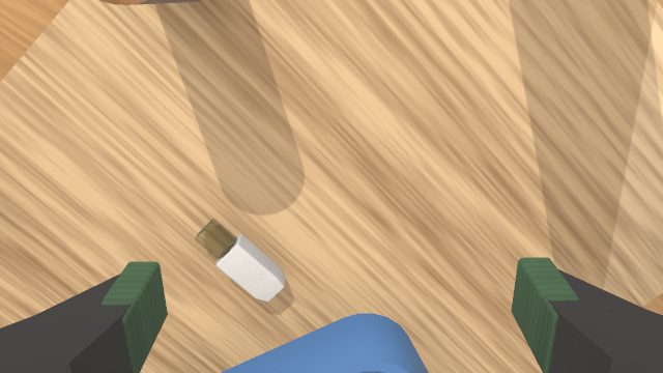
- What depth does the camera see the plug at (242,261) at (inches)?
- 9.6 inches
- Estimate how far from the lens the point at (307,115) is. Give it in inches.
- 9.3 inches
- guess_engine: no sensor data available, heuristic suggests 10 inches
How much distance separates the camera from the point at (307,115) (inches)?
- 9.3 inches
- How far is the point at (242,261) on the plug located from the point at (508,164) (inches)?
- 5.1 inches
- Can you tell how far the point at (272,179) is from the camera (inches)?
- 9.7 inches
